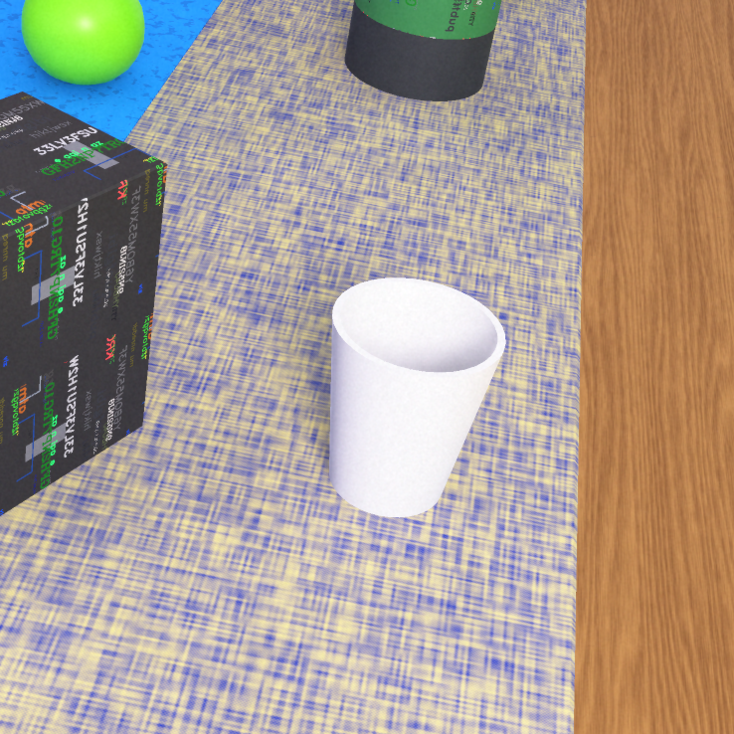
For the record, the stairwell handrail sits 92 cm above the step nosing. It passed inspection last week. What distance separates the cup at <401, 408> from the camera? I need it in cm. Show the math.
Actual size ≈ 9.1 cm
Opposite edges: (414, 514), (419, 279)
Apparent size = sqrt((419 - 414)^2 + (514 - 279)^2) = 235 px
Focal length ≈ 1510 px
Distance = focal length * actual size / apparent size = 1510 * 9.1 / 235 = 58.5 cm
